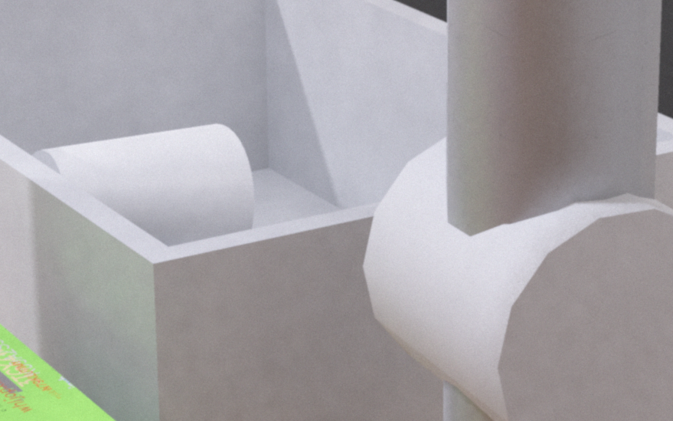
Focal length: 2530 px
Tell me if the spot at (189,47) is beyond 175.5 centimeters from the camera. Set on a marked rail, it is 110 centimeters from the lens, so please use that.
No
